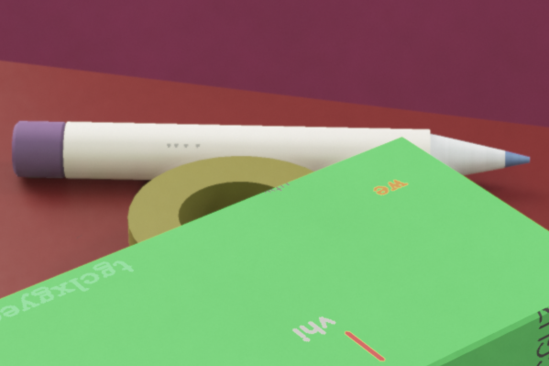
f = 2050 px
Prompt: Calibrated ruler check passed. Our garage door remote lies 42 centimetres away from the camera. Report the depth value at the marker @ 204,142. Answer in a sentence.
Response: The marker @ 204,142 sits about 57.9 centimetres away.

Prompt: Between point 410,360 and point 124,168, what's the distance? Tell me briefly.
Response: Straight line: 21.6 centimetres.

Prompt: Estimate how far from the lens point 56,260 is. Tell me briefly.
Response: 55.6 centimetres from the camera.

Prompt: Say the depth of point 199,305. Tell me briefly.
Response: 39.3 centimetres from the camera.

